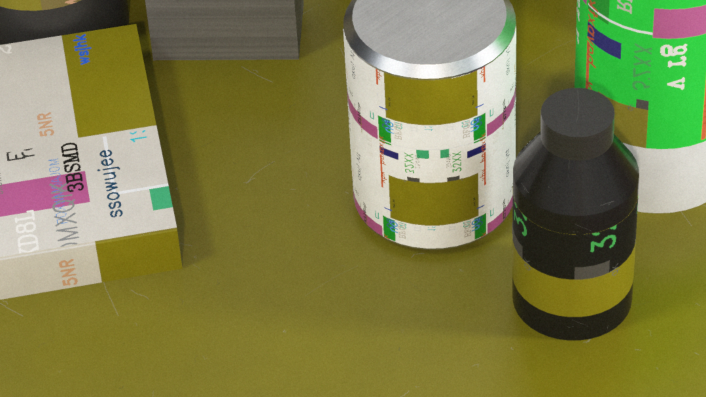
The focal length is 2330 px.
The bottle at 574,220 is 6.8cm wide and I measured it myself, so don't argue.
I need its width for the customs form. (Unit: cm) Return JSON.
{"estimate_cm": 6.8}
